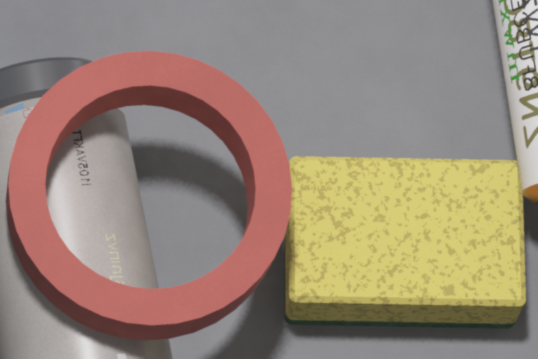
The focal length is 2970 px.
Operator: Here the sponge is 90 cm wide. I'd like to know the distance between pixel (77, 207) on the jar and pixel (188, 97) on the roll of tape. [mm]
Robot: Approx. 58 millimetres.
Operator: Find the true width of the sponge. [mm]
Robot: About 90 millimetres, going by the photo. Is 90 cm a typo?
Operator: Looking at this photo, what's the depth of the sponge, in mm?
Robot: Approx. 1116 millimetres.
